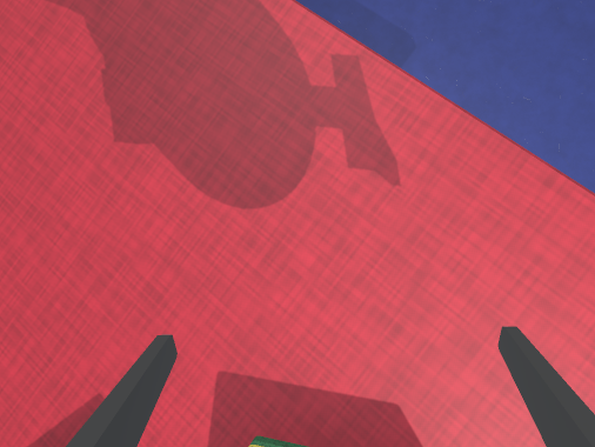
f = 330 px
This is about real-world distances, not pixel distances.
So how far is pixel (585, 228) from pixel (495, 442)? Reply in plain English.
Taking depth into account, pixel (585, 228) and pixel (495, 442) are 10.9 centimetres apart.
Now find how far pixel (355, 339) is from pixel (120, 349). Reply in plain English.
Between pixel (120, 349) and pixel (355, 339), the distance is 13.6 centimetres.
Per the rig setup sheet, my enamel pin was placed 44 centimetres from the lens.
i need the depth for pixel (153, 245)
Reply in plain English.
The depth of pixel (153, 245) is 20.9 centimetres.
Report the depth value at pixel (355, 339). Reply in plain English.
Relative to the camera, pixel (355, 339) sits at a depth of 17.4 centimetres.
